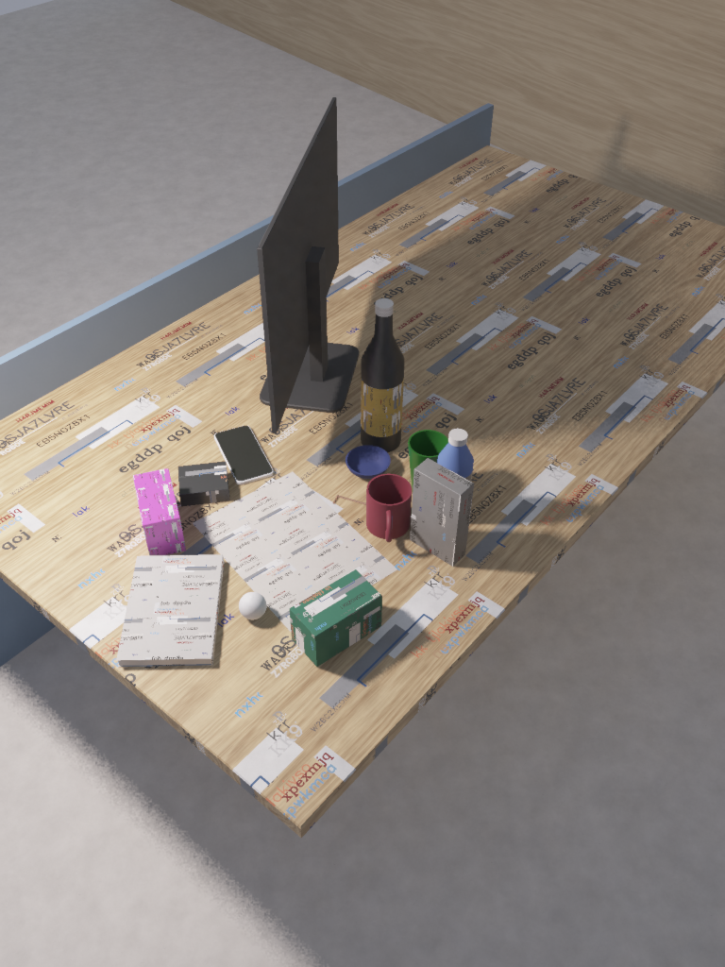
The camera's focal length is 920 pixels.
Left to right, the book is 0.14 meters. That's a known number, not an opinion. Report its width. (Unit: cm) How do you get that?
True size = 14.0 cm (your figure)
So the width is 14.0 cm.
